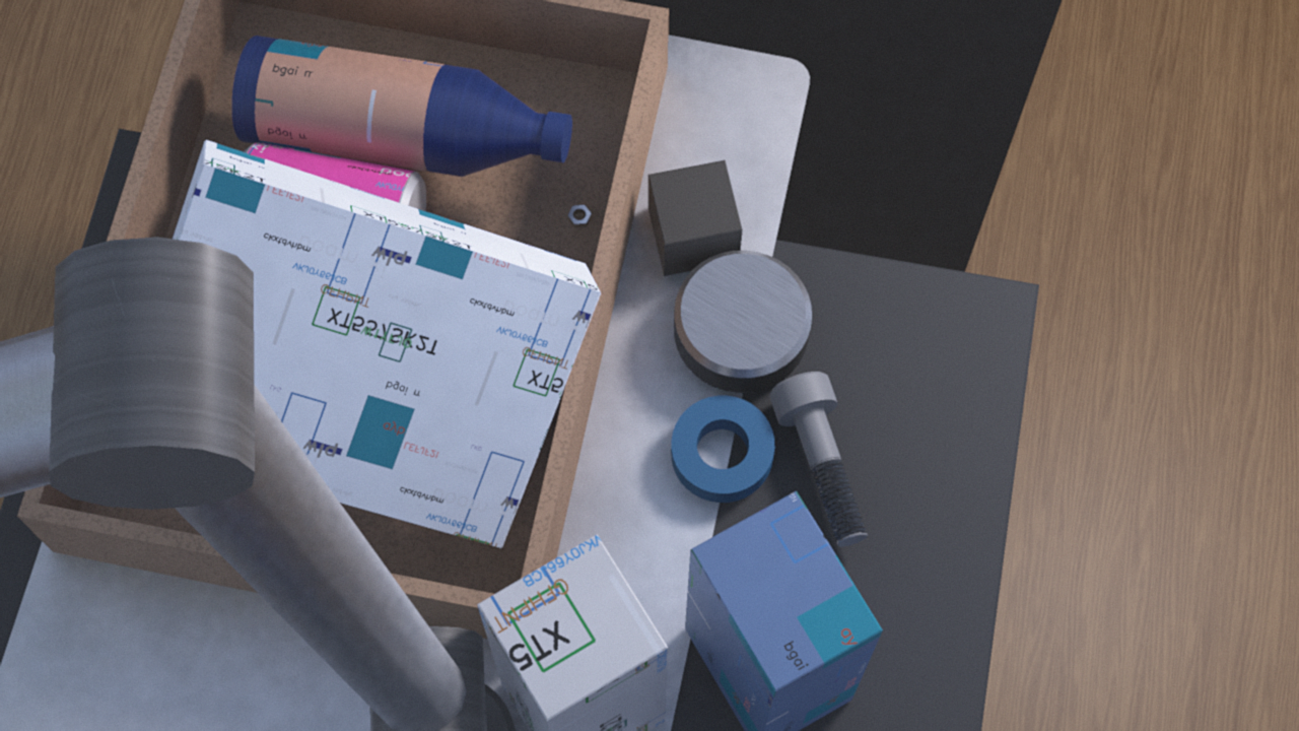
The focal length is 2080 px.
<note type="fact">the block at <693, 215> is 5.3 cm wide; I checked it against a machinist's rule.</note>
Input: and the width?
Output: 5.3 cm.
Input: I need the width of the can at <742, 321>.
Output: 8.4 cm.
